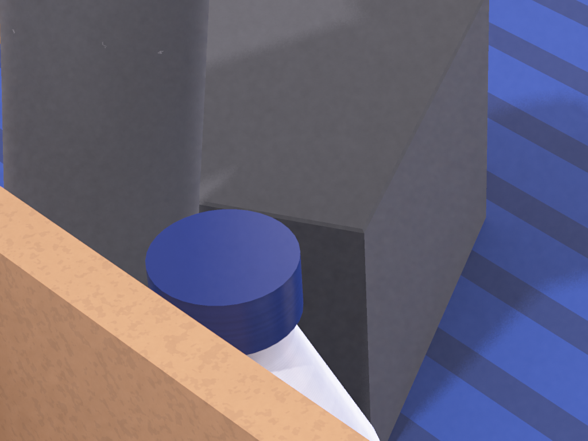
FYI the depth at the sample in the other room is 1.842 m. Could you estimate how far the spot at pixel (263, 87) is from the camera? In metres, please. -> Seen from the camera, the spot at pixel (263, 87) lies at a depth of 0.589 m.
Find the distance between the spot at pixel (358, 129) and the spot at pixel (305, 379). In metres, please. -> Measured point to point, the spot at pixel (358, 129) and the spot at pixel (305, 379) are 0.196 m apart.
